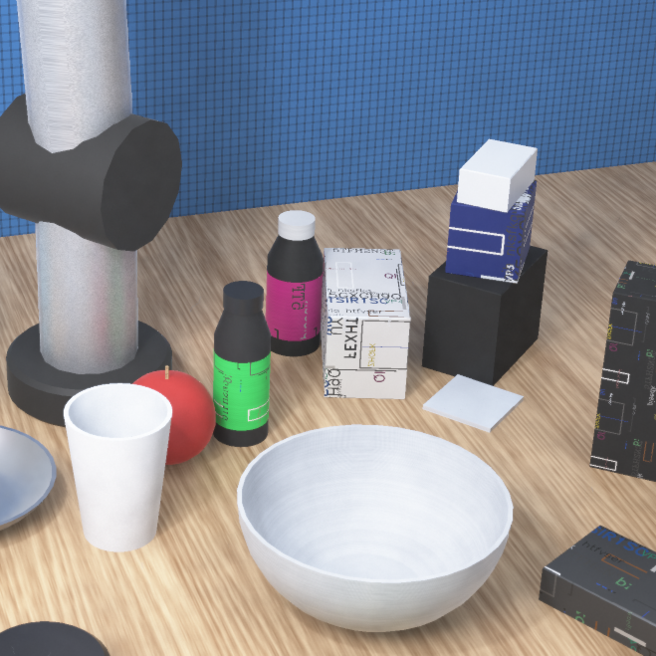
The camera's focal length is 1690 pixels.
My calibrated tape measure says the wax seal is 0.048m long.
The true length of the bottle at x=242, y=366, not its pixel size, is 0.13m.
